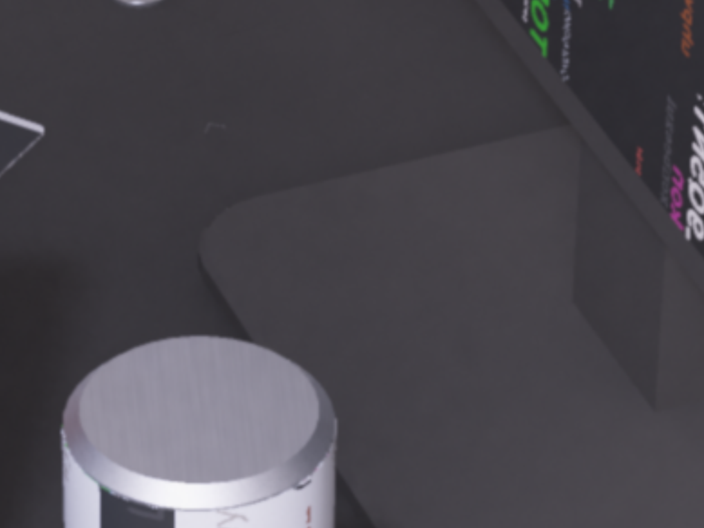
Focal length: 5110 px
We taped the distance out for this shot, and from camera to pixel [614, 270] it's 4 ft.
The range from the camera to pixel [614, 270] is 4 ft.
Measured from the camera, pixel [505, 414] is 4 ft away.
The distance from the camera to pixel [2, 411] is 4 ft.
